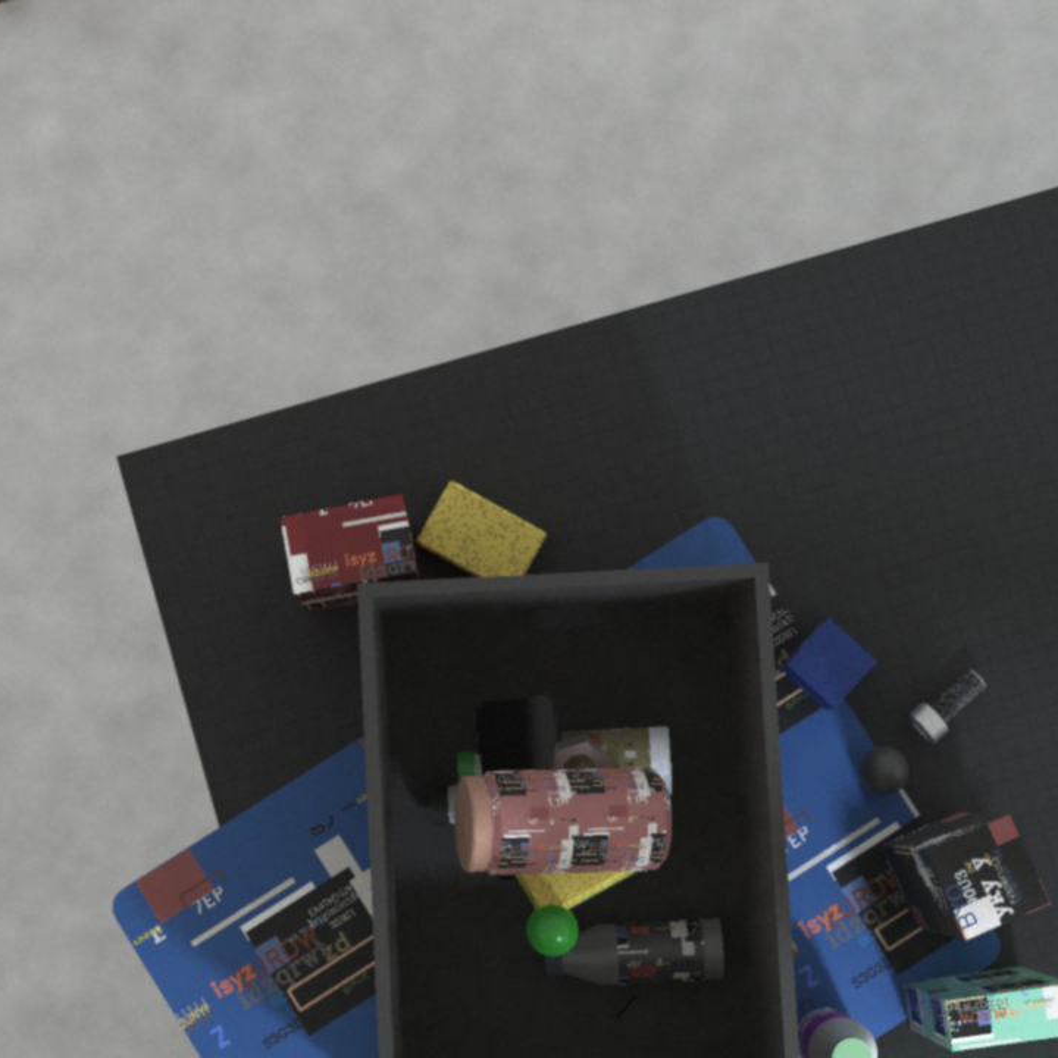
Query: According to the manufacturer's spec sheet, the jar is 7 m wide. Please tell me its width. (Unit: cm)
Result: It looks closer to 7 cm, so I'd double-check that 7 m.
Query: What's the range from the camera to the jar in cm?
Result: Around 180 cm.
